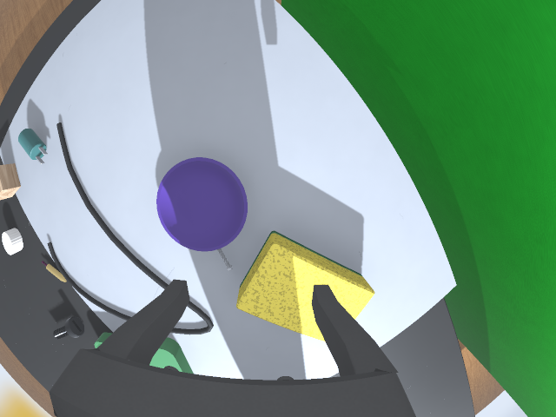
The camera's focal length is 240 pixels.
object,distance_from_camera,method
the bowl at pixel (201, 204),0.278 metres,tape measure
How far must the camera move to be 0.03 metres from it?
0.248 metres.
